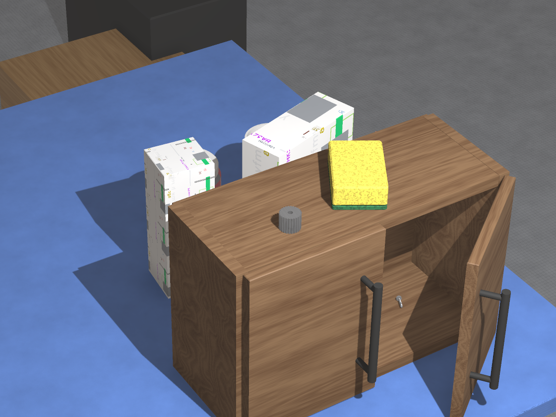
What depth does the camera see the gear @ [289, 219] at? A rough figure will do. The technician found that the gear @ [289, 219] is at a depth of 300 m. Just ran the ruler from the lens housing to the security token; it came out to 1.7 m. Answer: 300 m can't be right. It looks like about 1.8 m.
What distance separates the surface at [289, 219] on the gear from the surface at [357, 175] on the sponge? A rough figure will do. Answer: 0.1 m
